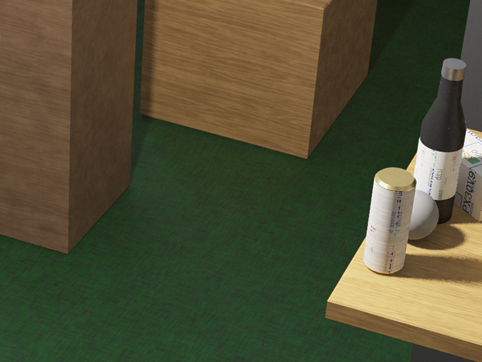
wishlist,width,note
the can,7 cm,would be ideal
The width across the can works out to 5 cm.
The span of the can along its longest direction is 14 cm.
